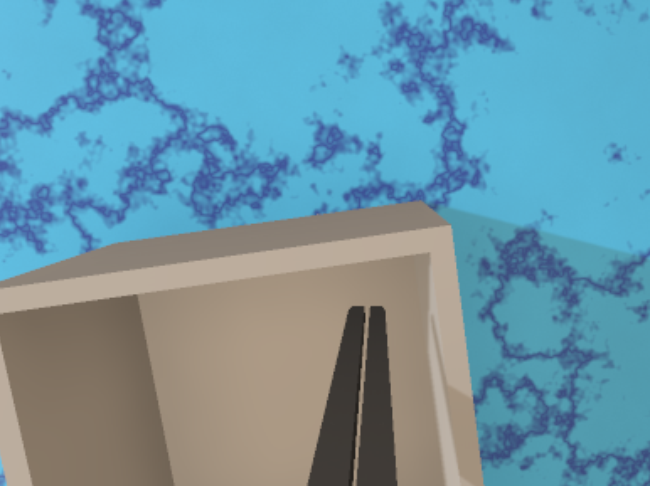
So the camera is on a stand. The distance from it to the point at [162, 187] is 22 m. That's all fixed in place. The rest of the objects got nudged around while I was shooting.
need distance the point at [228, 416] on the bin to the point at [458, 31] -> 16.6 cm.
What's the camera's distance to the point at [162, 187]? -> 22 m can't be right. It looks like about 21.5 cm.
